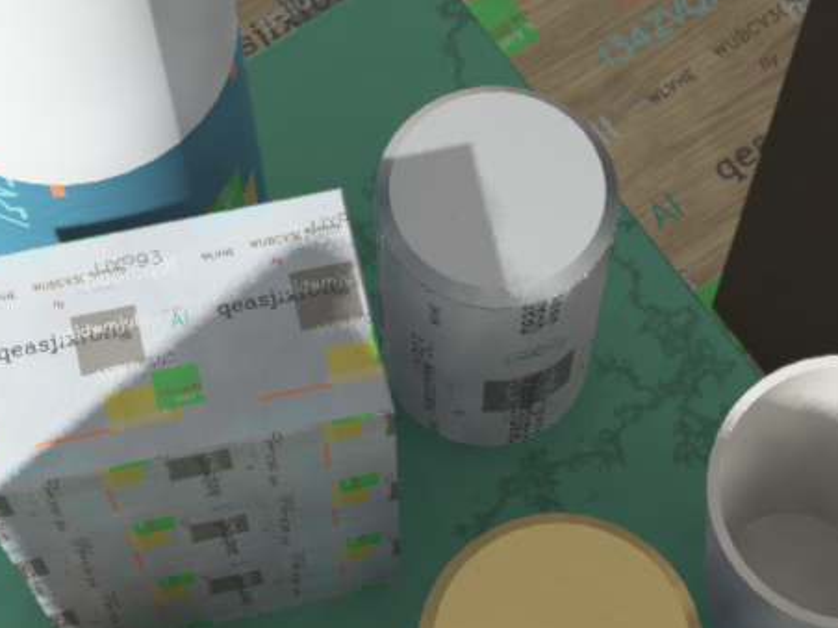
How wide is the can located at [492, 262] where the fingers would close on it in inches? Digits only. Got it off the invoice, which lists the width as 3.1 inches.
3.1
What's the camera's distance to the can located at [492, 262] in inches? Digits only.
29.2
